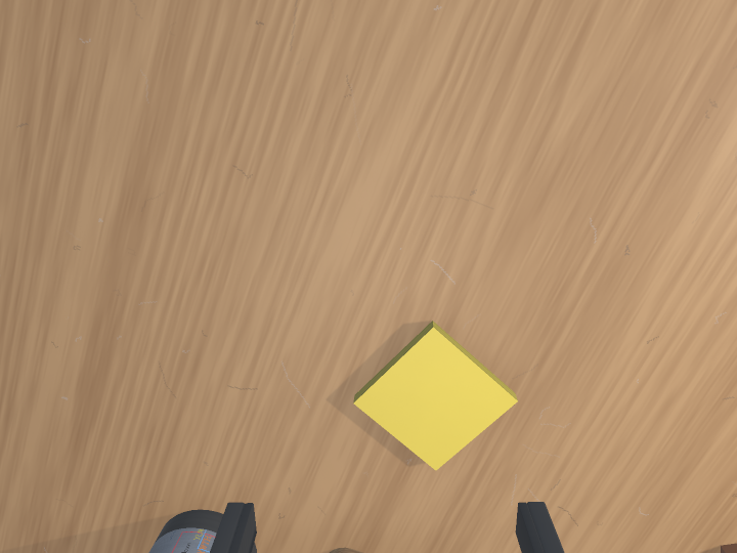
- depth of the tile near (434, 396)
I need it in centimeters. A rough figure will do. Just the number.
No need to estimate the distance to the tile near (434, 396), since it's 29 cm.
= 29
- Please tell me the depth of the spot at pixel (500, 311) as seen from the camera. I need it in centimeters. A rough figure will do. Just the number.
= 28
